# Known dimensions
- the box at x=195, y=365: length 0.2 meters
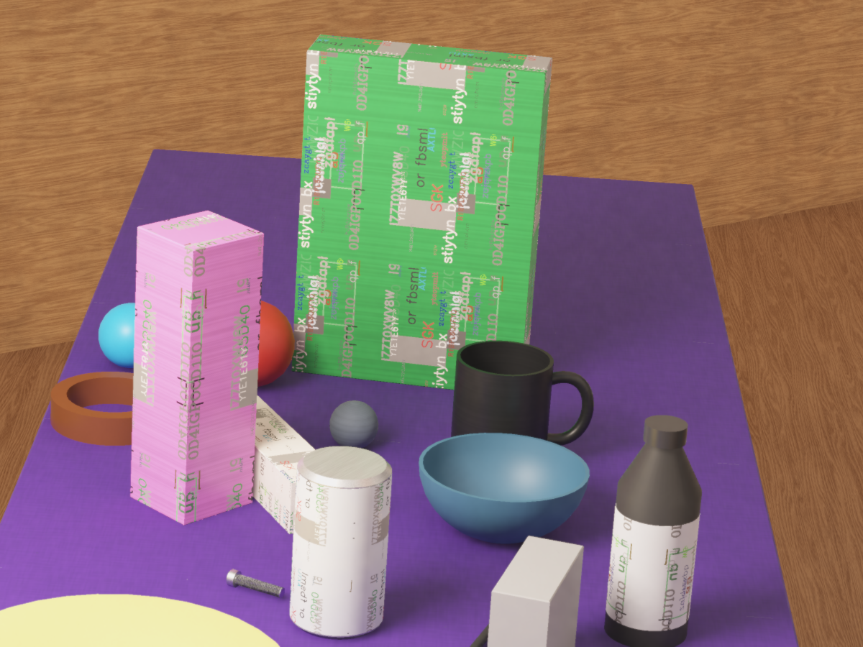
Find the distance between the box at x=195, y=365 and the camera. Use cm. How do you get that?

Actual size ~ 20.0 cm, as given
Edges: (188, 523), (201, 212)
Size in pixels = sqrt((201 - 188)**2 + (523 - 212)**2) = 311 px
Focal length ~ 2700 px
Depth = focal length * actual size / size in pixels = 2700 * 20.0 / 311 = 173.6 cm
